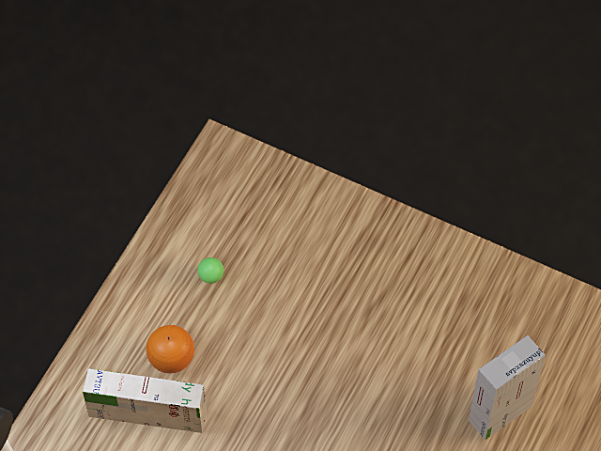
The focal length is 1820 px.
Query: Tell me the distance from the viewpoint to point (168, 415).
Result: 2.59 m
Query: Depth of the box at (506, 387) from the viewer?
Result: 2.49 m
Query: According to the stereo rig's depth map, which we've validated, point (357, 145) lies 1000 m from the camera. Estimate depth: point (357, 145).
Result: It looks closer to 3.91 m, so I'd double-check that 1000 m.
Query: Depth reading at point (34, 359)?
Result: 3.66 m
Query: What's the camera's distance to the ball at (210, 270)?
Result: 2.72 m
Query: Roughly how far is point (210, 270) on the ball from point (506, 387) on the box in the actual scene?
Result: 0.5 m
